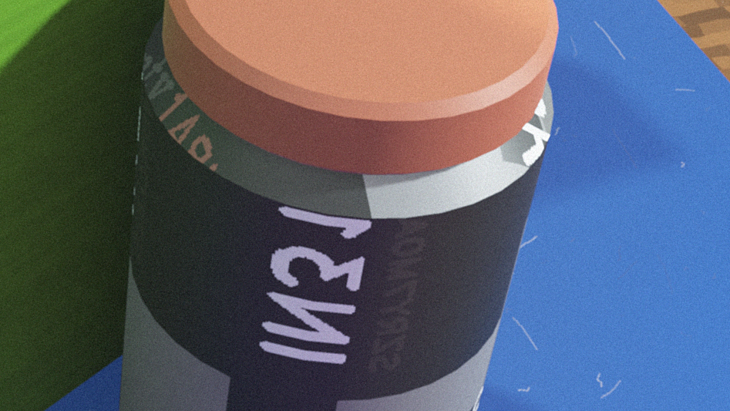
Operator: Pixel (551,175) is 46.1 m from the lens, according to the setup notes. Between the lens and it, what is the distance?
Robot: It looks closer to 46.1 centimetres, so I'd double-check that 46.1 m.
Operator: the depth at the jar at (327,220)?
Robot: 29.7 centimetres
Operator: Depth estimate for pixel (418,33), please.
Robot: 30.3 centimetres
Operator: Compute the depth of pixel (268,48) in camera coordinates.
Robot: 29.4 centimetres
